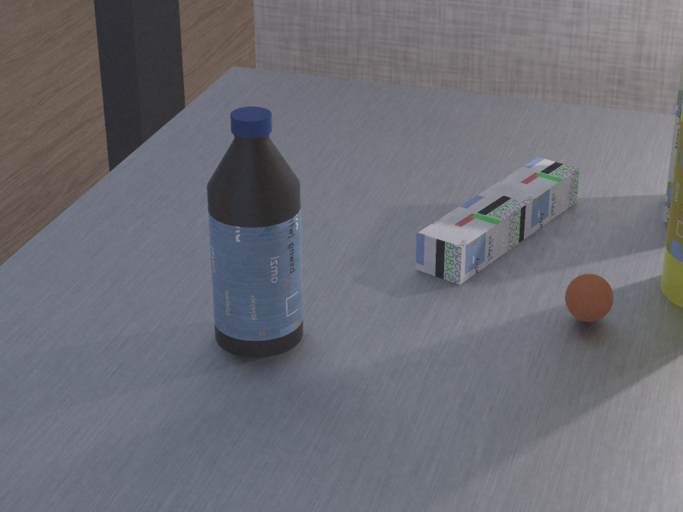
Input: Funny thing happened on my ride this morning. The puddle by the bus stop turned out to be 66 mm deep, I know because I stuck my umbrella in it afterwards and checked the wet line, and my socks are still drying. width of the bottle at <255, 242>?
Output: About 68 mm
